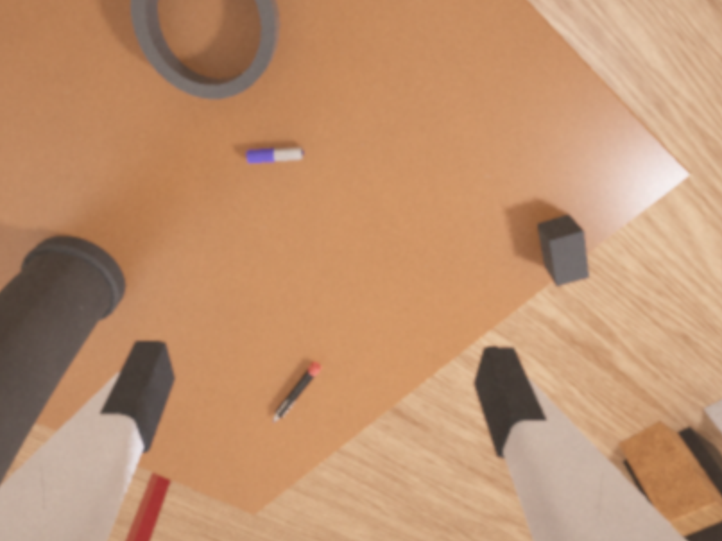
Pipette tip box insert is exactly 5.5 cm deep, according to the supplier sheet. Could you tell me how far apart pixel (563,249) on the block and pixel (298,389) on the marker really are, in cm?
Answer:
Approx. 30 centimetres.
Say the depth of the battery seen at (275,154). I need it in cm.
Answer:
Approx. 36.6 centimetres.
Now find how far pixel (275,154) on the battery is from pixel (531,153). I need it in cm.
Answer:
Approx. 20.3 centimetres.
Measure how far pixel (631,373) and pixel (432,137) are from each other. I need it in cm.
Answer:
Approx. 160.4 centimetres.
